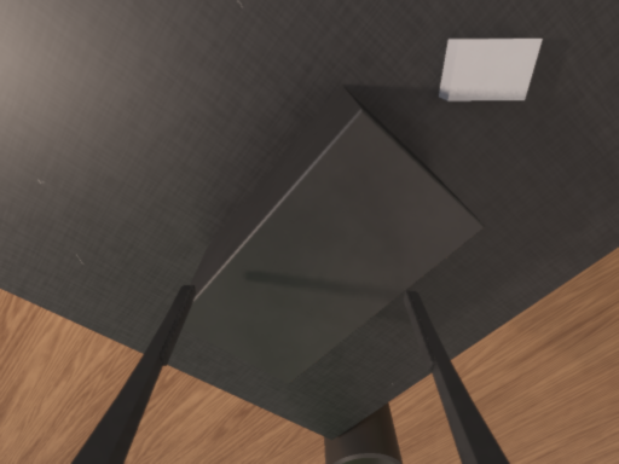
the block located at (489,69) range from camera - 18.2 cm
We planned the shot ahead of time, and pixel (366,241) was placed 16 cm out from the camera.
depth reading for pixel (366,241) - 16 cm
